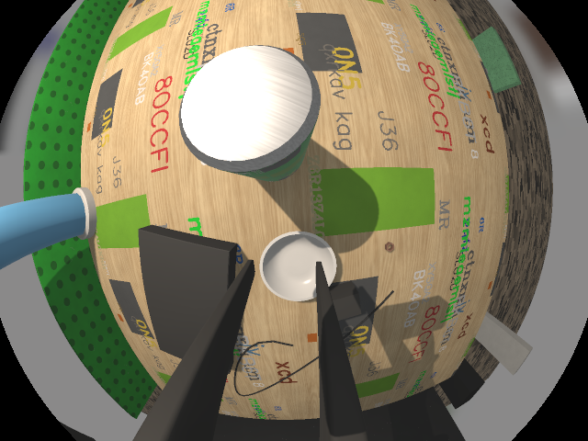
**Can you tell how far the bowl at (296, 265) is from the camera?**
20.2 cm

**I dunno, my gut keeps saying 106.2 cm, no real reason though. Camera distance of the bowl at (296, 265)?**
20.2 cm

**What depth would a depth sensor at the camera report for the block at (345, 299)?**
18.2 cm

